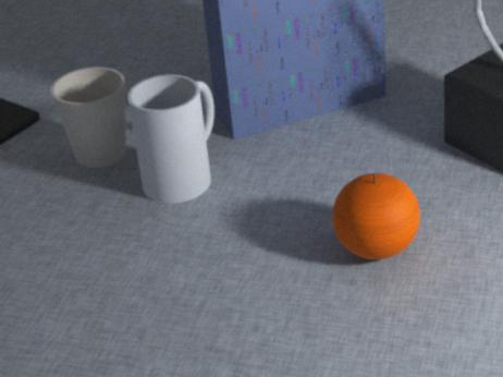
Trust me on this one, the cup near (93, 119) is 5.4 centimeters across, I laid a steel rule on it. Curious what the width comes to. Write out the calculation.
True span = 5.4 cm (from the question)
So the width is 5.4 cm.
